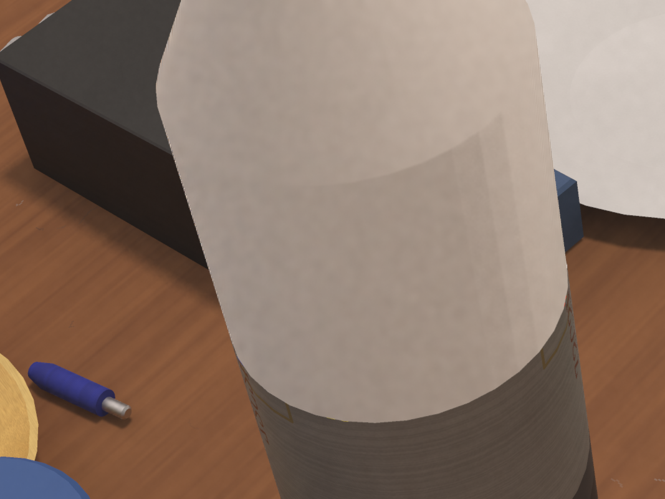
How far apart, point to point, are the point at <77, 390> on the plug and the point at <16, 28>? 24.9 centimeters.
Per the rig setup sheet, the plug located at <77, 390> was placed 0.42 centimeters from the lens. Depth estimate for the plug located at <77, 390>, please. I think there's been a mix-up: it looks like 68.6 centimeters, not 0.42 centimeters.
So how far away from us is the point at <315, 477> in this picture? 48.1 centimeters.
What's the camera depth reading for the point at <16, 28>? 87.4 centimeters.
